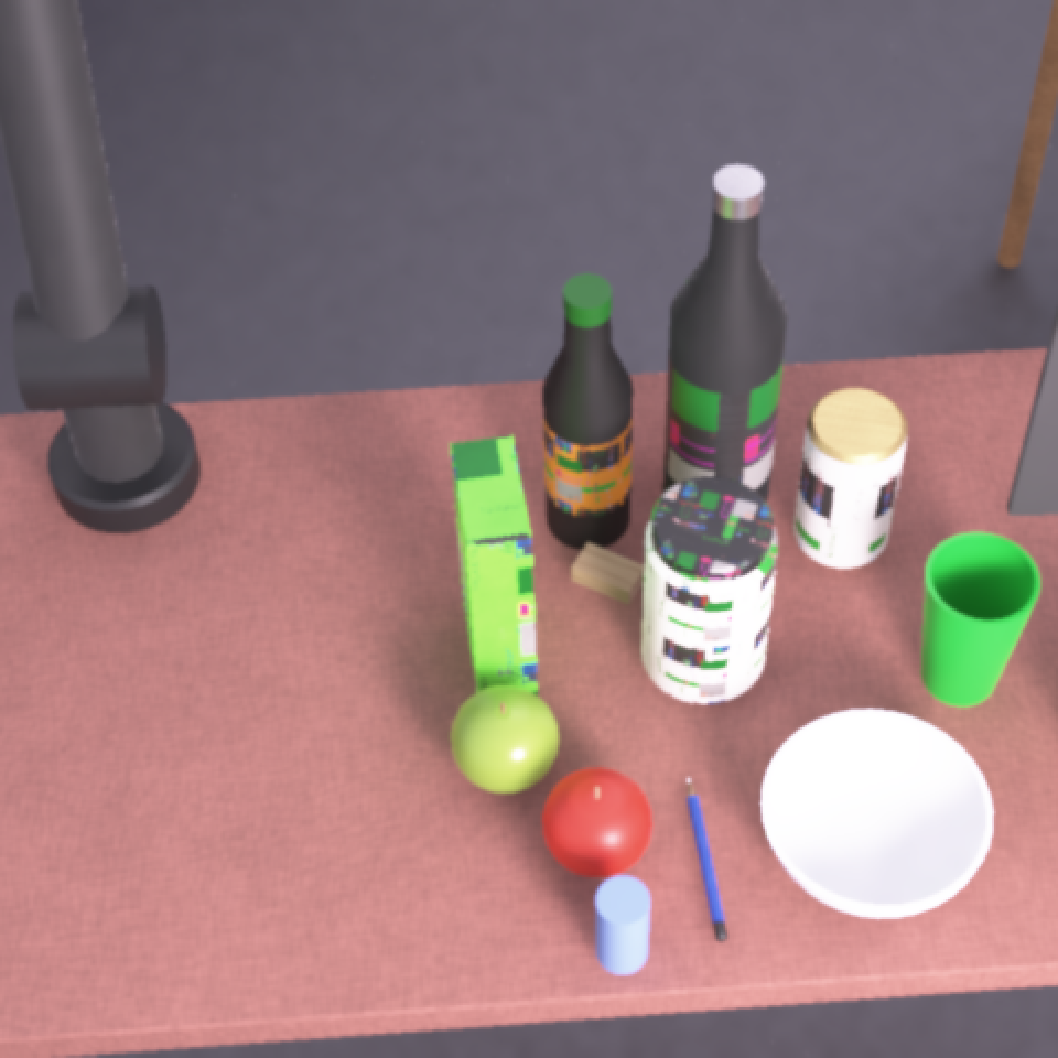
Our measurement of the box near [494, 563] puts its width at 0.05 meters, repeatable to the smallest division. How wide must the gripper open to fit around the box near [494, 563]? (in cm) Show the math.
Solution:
Real size = 5.0 cm (as stated)
So the width is 5.0 cm.
